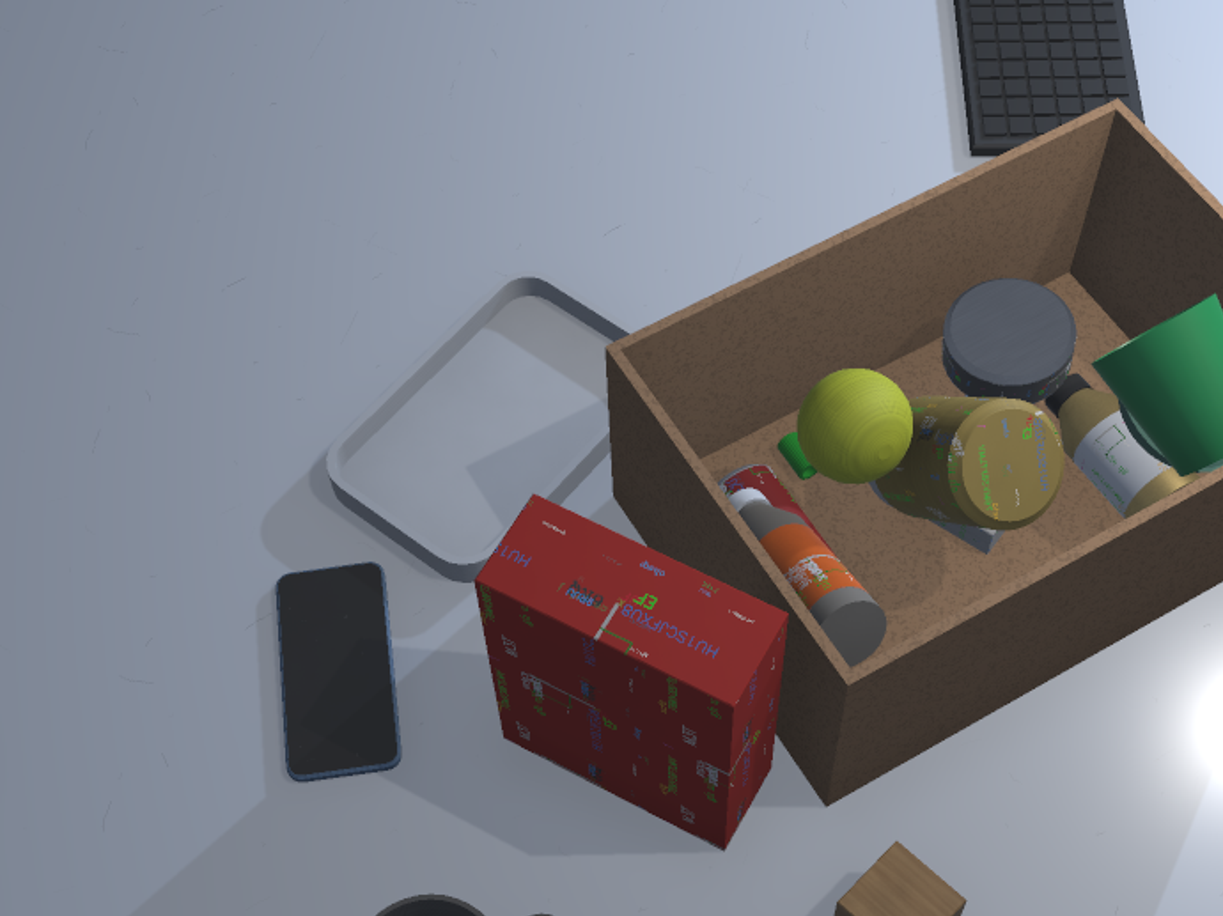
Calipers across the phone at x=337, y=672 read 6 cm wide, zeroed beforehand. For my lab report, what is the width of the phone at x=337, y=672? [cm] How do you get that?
True size ~ 6.0 cm (your figure)
So the width is 6.0 cm.
